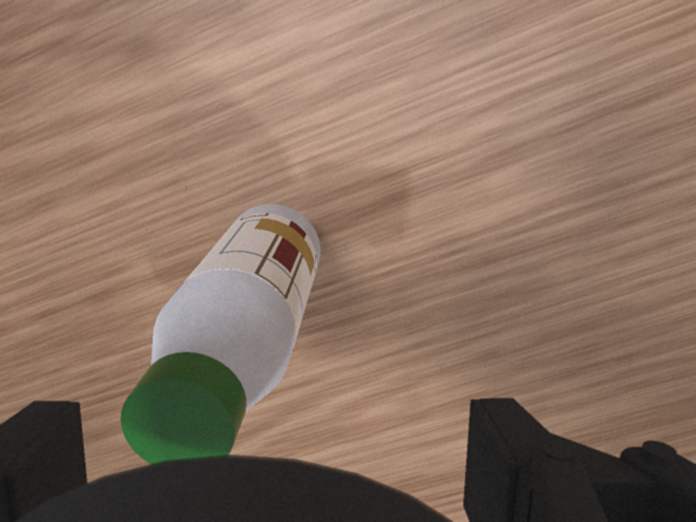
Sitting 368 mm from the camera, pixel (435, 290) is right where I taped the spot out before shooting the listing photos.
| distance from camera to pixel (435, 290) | 368 mm |
